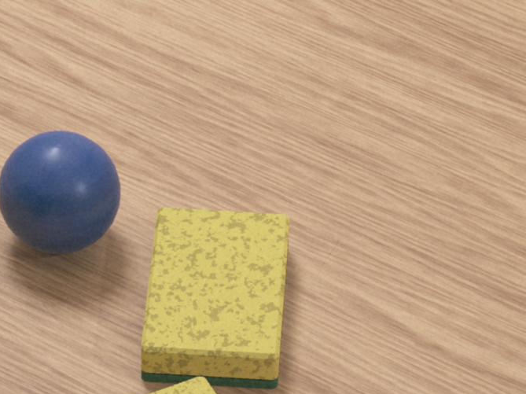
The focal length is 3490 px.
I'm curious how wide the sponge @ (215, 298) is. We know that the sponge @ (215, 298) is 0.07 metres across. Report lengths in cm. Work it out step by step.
True size = 7.0 cm (your figure)
So the width is 7.0 cm.
